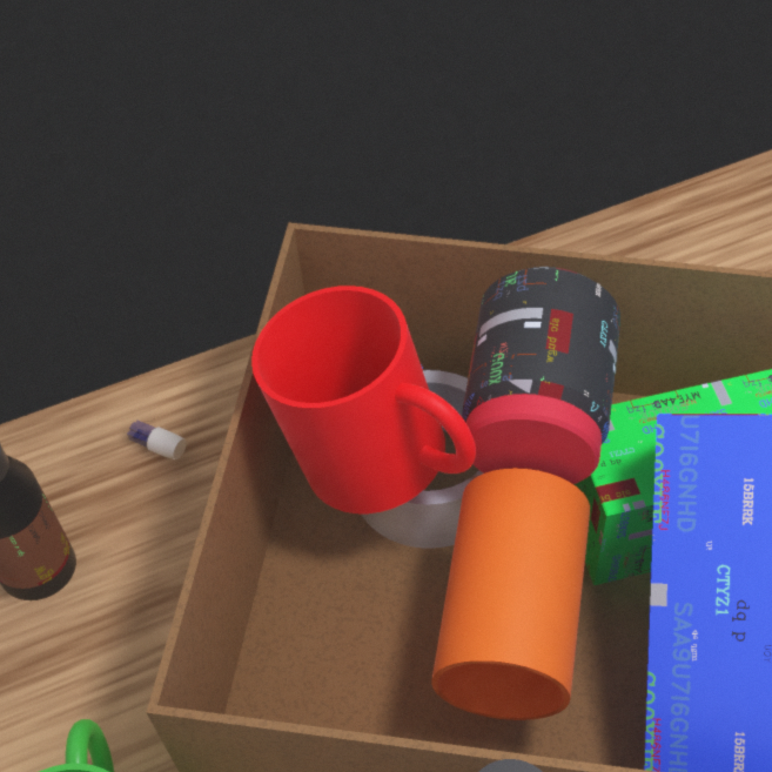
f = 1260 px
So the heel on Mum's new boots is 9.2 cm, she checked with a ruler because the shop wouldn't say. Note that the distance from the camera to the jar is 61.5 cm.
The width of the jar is 7.3 cm.
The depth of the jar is 61.5 cm.
